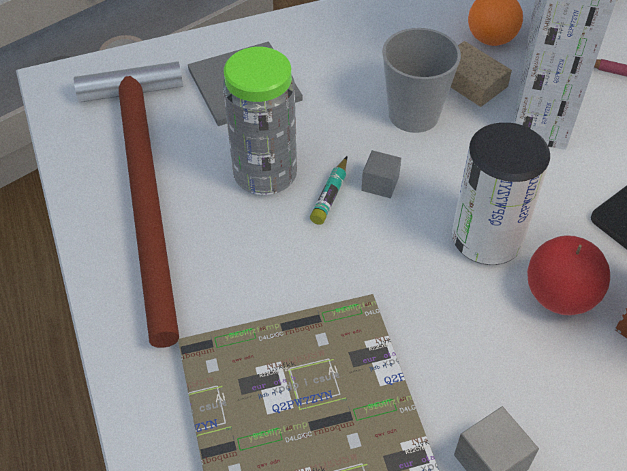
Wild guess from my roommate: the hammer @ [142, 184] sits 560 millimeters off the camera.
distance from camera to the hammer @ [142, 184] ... 783 millimeters.
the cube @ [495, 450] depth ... 605 millimeters.
